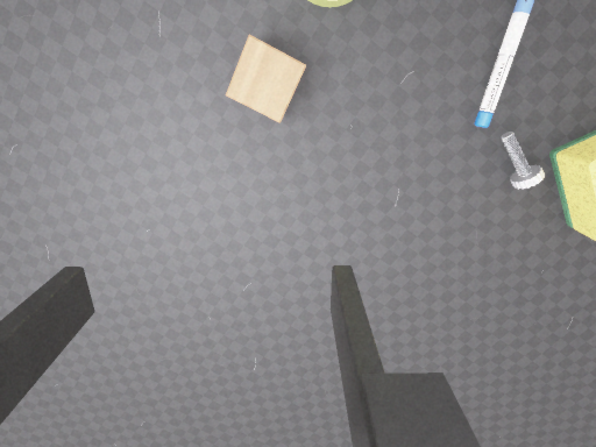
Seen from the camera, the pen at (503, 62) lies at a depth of 213 mm.
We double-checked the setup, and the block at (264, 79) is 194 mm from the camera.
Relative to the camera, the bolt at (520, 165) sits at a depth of 233 mm.
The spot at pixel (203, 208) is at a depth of 259 mm.
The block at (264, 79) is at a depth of 194 mm.
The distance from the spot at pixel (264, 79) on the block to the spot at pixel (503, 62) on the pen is 145 mm.
